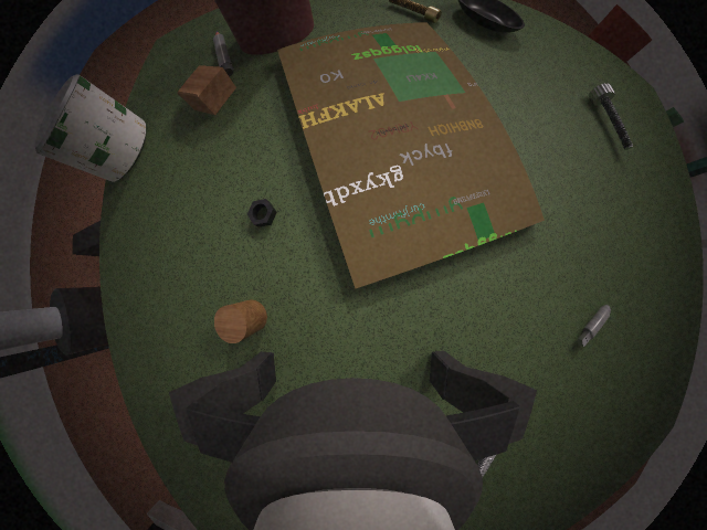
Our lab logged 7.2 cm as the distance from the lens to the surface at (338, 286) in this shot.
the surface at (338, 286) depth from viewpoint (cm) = 7.2
